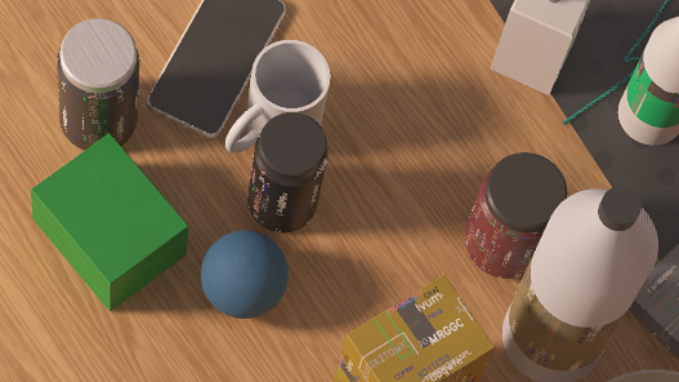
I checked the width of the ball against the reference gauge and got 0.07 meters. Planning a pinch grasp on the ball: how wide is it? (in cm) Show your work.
Real span ≈ 7.0 cm (your figure)
So the width is 7.0 cm.
